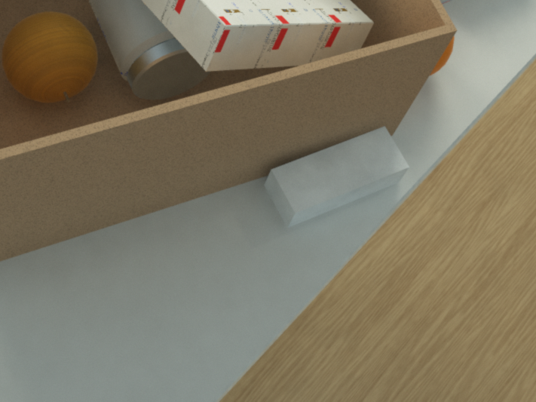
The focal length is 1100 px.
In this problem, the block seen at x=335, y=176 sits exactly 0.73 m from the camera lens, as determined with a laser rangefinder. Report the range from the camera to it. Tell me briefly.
0.73 m from the camera.
